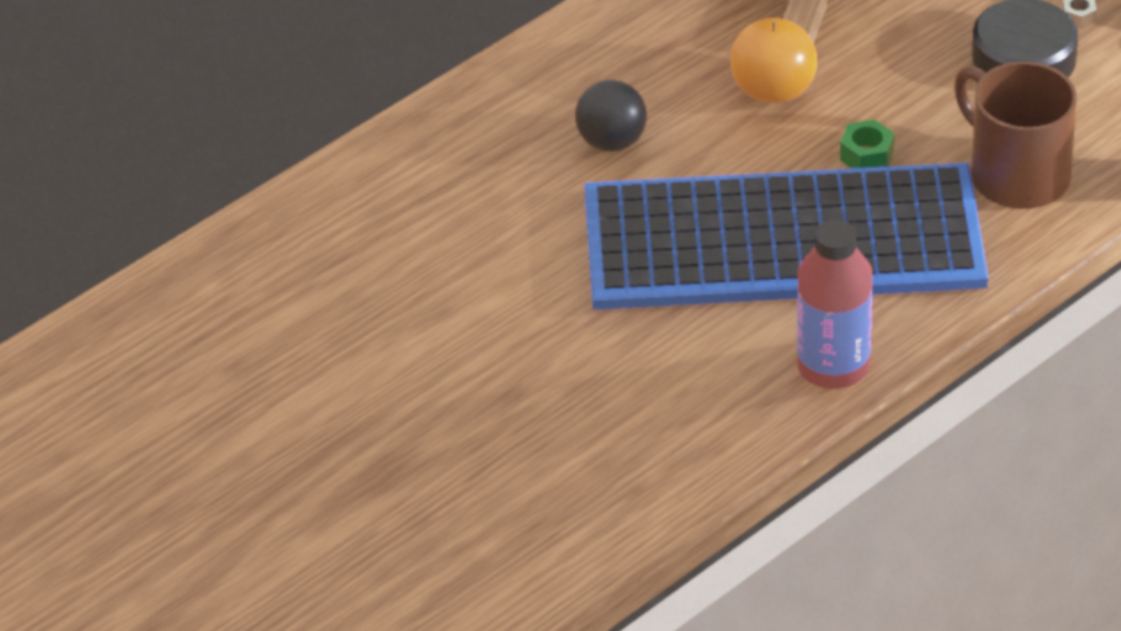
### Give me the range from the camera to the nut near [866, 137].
3.3 m

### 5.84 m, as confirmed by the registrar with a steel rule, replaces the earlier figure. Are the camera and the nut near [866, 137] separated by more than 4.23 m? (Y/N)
Y

